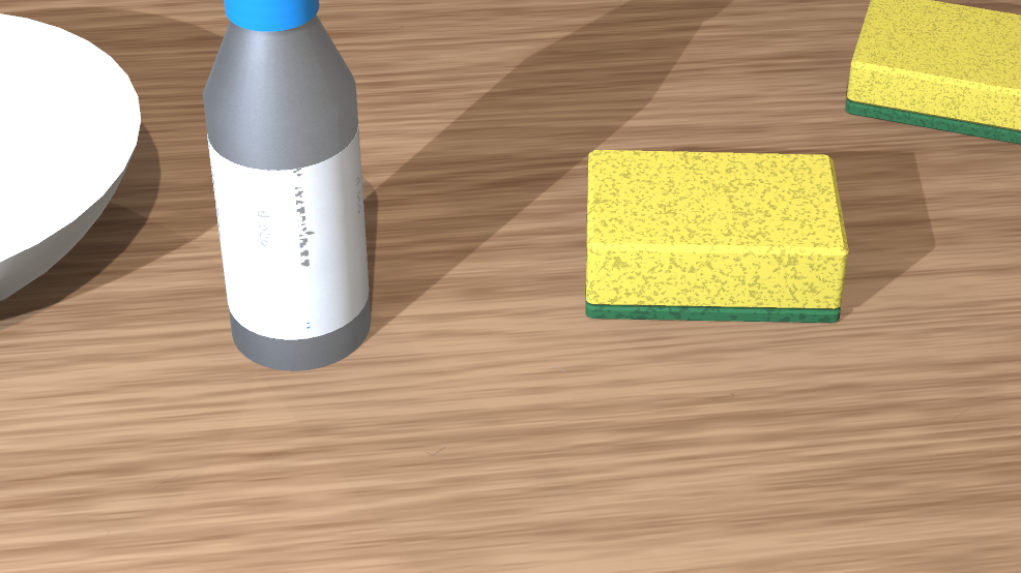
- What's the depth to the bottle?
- 598 mm
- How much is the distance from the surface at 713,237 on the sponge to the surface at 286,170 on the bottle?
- 160 mm
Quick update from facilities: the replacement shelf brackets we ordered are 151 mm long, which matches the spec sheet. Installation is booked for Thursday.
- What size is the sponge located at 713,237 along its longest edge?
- 95 mm
